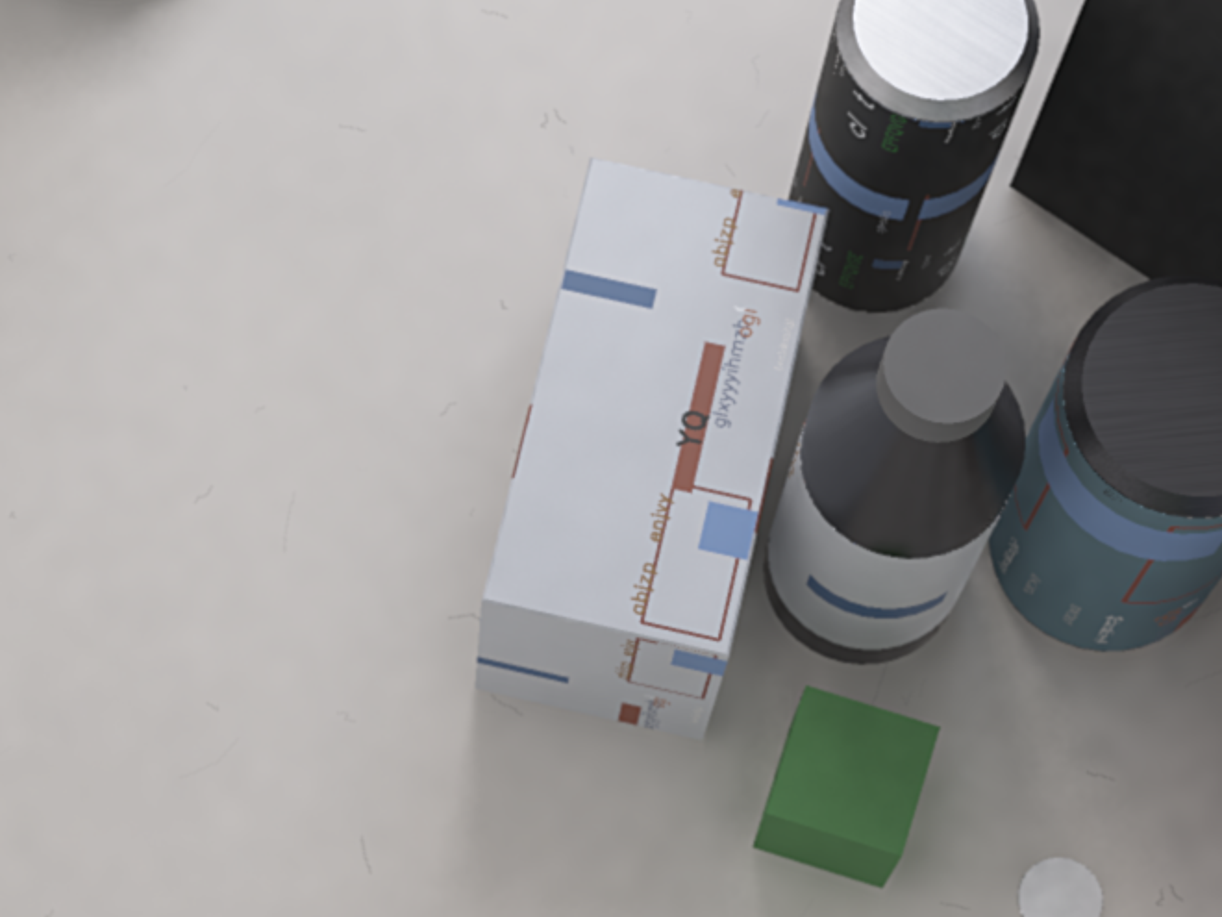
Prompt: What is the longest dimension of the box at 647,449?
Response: 149 mm

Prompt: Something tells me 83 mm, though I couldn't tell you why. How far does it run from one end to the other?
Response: 149 mm

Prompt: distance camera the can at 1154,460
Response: 858 mm

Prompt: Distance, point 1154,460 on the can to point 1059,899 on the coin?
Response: 148 mm

